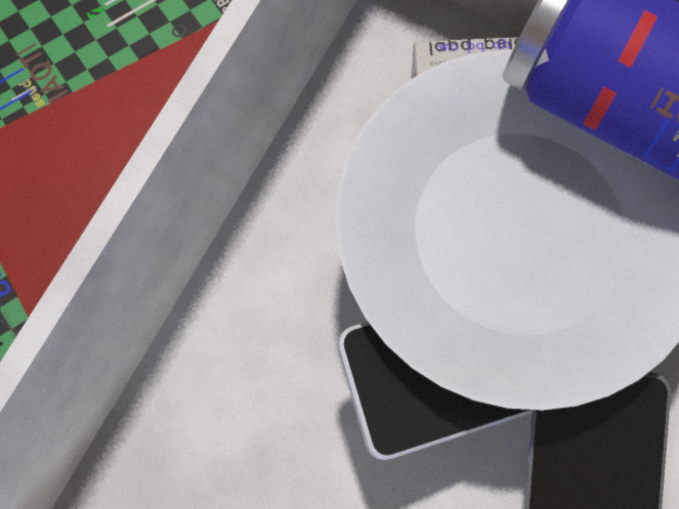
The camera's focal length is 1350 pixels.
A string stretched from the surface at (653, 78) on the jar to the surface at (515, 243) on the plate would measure 5.1 in.
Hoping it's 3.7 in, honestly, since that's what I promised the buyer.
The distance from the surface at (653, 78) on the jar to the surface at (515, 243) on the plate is 5.1 in.
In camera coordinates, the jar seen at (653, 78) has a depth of 27 in.
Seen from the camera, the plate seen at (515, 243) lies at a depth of 29.9 in.
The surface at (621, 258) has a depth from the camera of 29.9 in.
